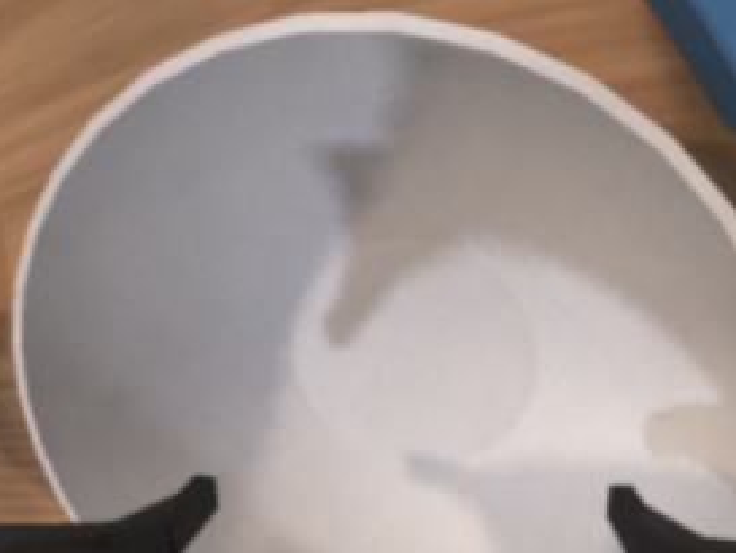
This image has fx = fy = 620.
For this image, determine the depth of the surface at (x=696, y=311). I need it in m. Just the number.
0.122
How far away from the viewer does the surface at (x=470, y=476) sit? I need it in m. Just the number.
0.189
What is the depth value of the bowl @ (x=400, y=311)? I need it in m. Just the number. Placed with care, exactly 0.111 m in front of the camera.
0.111
